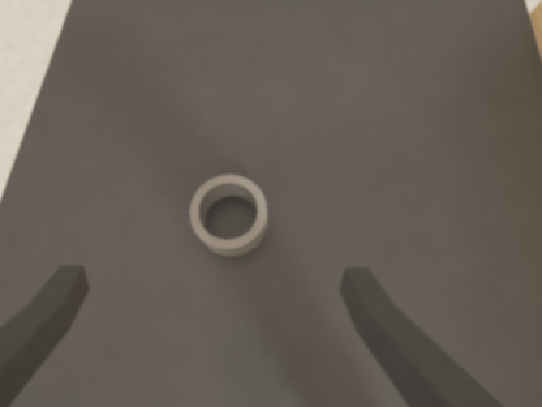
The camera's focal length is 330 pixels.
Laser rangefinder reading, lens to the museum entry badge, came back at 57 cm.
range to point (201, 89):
53 cm
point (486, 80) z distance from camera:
53.6 cm
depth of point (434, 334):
41.6 cm
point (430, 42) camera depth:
56.1 cm
